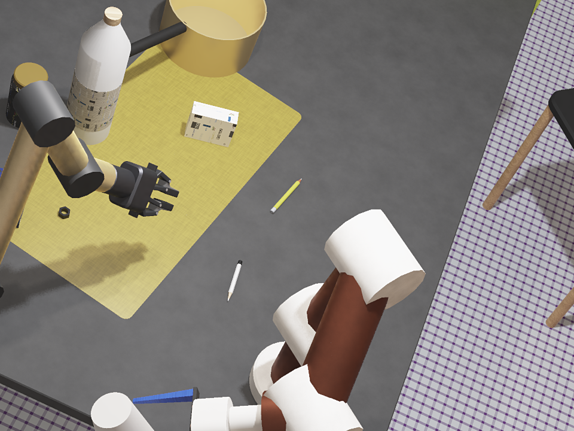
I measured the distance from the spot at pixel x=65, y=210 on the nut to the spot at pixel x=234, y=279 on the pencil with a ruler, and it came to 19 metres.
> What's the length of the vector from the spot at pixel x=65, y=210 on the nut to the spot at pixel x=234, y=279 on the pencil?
I think there's been a mix-up: it looks like 0.33 metres, not 19 metres.
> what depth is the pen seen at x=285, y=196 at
2.53 metres
